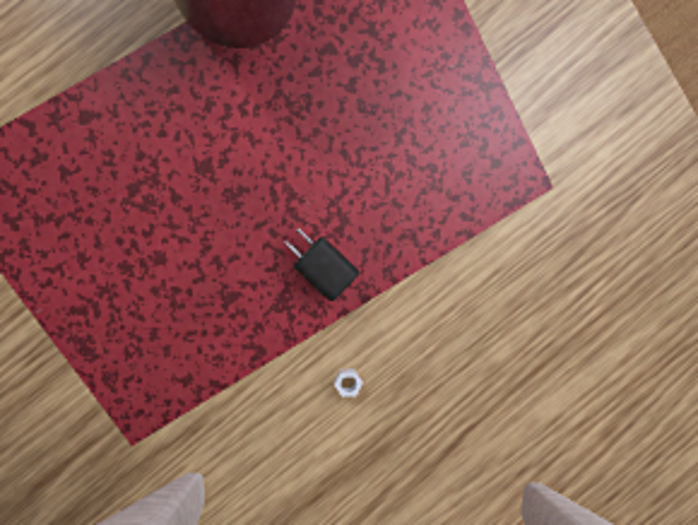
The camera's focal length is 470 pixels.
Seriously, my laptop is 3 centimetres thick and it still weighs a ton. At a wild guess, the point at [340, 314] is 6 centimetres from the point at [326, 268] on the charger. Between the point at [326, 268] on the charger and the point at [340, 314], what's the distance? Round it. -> Roughly 5 centimetres.
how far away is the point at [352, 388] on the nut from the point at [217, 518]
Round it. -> Roughly 15 centimetres.
